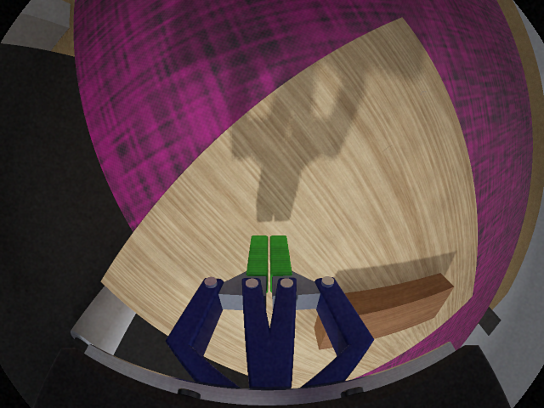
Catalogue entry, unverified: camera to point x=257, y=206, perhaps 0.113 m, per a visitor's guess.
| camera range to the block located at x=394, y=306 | 0.113 m |
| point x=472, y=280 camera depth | 0.155 m |
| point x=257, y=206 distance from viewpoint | 0.106 m |
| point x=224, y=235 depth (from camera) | 0.111 m |
